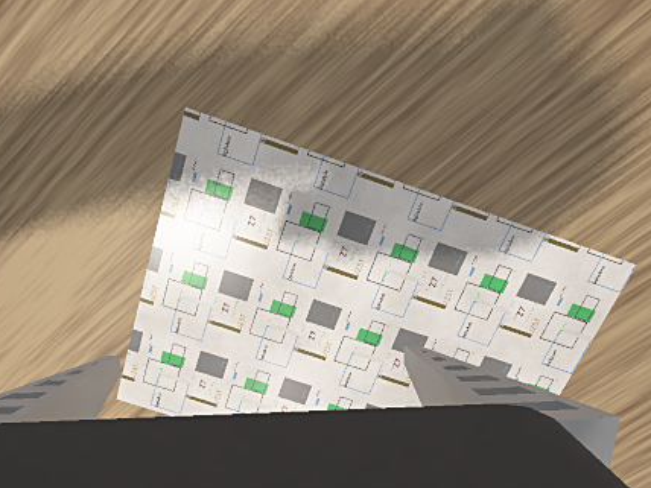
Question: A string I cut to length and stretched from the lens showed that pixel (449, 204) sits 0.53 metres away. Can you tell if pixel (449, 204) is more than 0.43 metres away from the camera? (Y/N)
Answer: Y.

